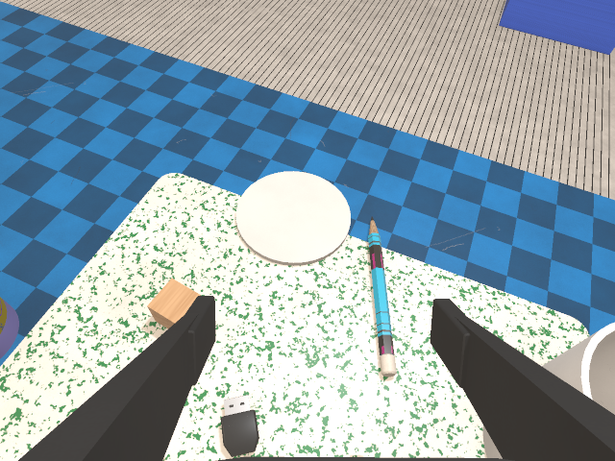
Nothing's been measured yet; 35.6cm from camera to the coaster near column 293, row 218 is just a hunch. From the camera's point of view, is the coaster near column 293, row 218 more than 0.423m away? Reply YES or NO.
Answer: NO
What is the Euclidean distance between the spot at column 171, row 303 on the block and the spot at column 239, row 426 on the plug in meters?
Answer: 0.081
